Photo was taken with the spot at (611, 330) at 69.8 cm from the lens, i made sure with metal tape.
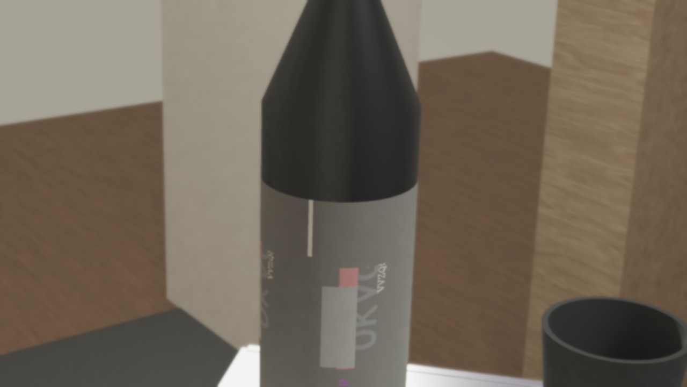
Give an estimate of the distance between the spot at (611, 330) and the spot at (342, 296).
16.5 cm
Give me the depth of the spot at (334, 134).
62.8 cm
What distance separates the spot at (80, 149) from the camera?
587.2 cm
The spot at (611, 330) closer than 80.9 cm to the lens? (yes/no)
yes
